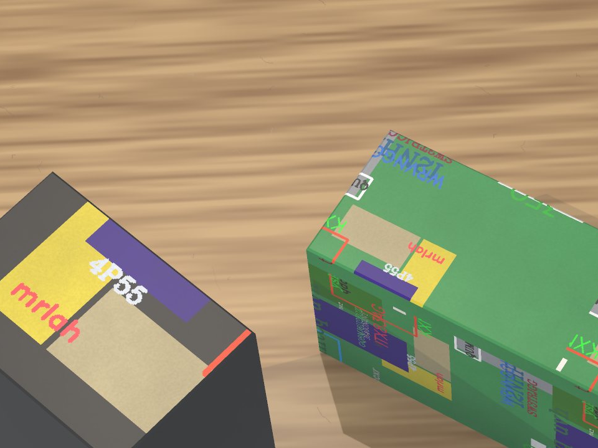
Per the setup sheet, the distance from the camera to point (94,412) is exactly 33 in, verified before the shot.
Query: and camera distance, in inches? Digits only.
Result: 33
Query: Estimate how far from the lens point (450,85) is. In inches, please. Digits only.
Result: 42.8
